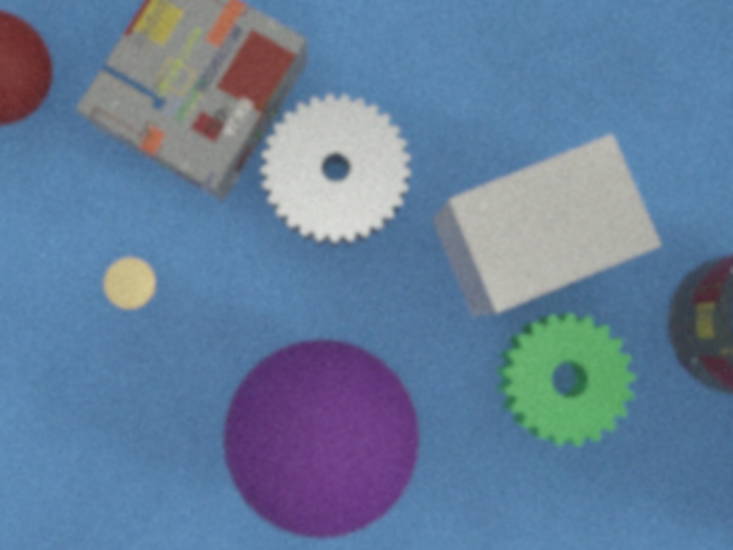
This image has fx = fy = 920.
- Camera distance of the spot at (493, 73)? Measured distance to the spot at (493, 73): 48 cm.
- 48 cm
